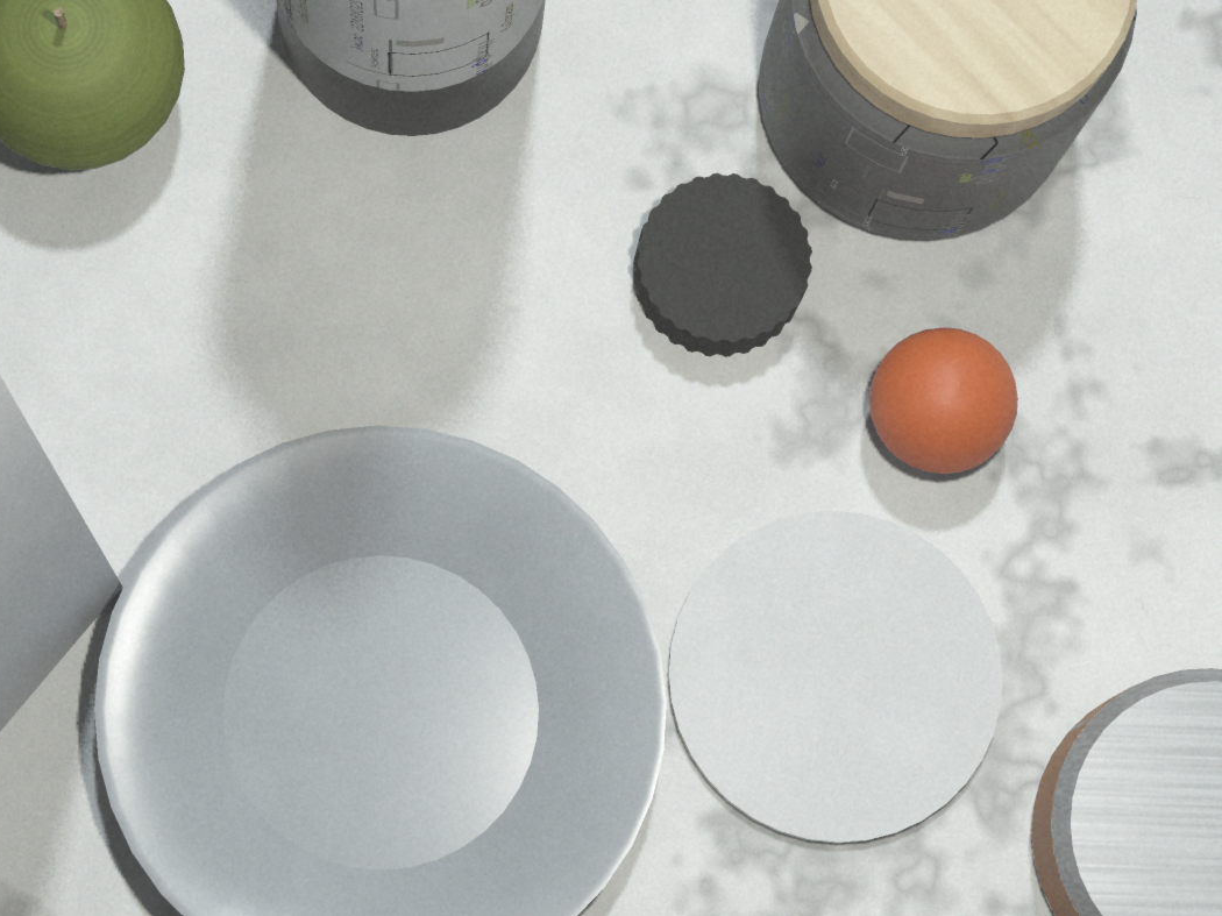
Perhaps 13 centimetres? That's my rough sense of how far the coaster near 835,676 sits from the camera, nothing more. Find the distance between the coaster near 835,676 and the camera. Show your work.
Physical size ≈ 9.0 cm
Edges: (715, 789), (953, 565)
Size in pixels = √((953 - 715)² + (789 - 565)²) = 327 px
Focal length ≈ 3050 px
Depth = focal length · physical size / size in pixels = 3050 · 9.0 / 327 = 83.9 cm
